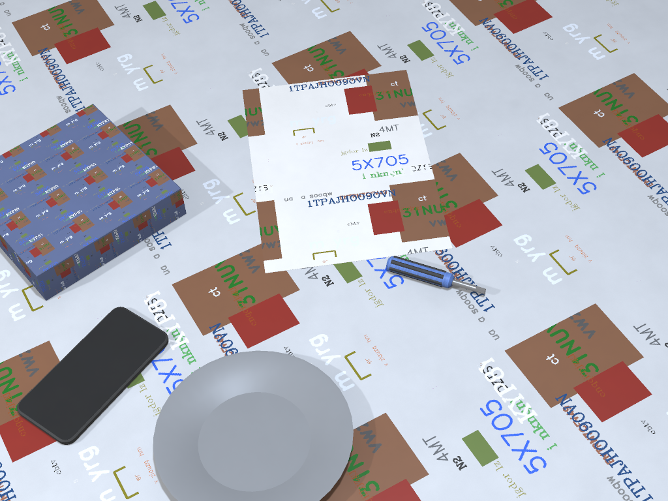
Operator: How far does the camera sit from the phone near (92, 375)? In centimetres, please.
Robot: 120.3 centimetres
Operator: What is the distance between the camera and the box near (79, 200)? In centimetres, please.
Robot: 130.7 centimetres
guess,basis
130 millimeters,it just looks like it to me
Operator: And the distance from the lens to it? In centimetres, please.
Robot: 130.7 centimetres
